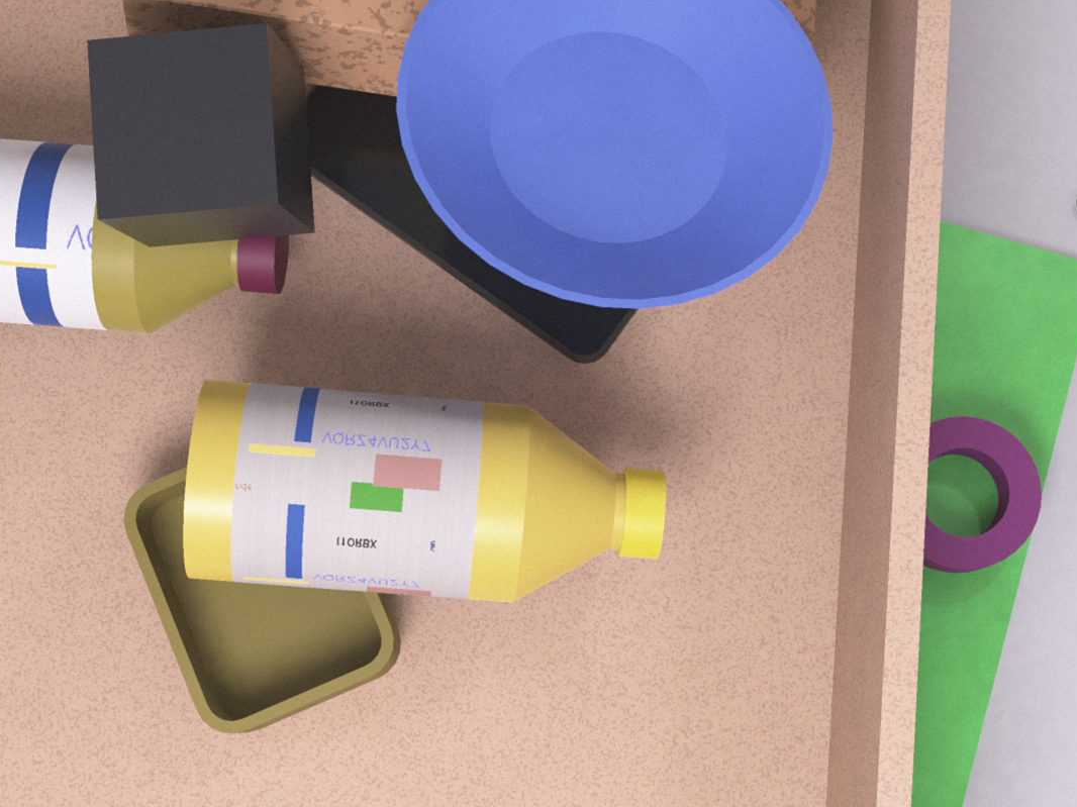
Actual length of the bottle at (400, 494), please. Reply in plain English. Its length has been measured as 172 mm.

172 mm end to end.

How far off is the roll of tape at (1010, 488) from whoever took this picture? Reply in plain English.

That's 773 mm.

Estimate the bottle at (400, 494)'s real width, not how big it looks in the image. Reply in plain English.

71 mm wide.

